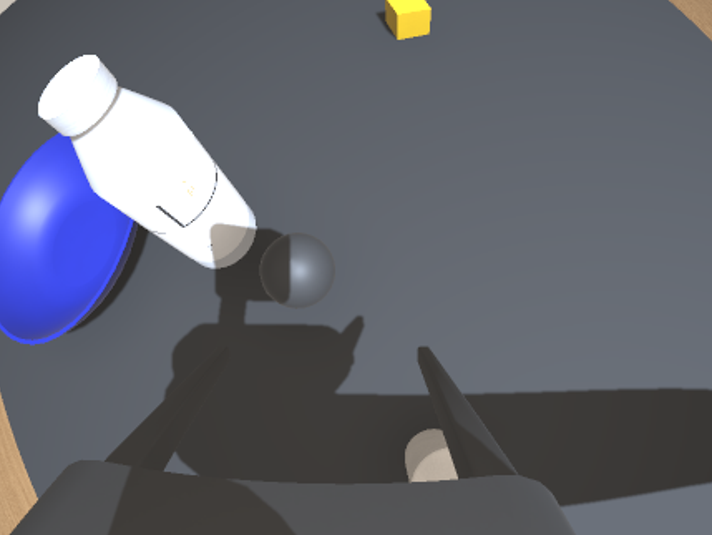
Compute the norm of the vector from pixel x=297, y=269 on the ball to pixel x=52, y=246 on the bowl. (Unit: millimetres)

237 mm

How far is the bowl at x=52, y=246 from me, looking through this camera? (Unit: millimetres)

265 mm

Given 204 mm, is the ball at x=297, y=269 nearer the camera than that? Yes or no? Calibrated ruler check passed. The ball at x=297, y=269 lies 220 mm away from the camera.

no

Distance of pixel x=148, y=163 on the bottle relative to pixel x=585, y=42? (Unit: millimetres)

410 mm

